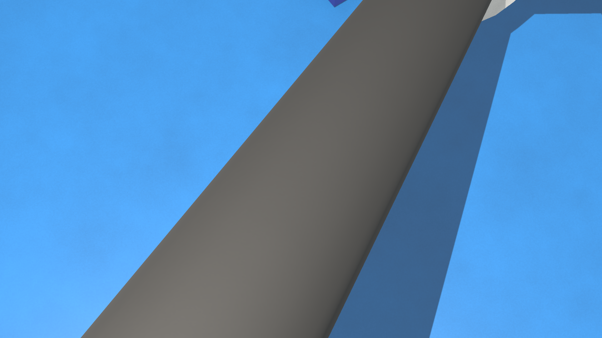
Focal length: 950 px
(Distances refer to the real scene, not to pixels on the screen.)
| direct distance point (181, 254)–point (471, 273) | 33 centimetres |
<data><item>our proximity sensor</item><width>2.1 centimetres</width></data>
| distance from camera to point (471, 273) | 50 centimetres |
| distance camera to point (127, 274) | 50 centimetres |
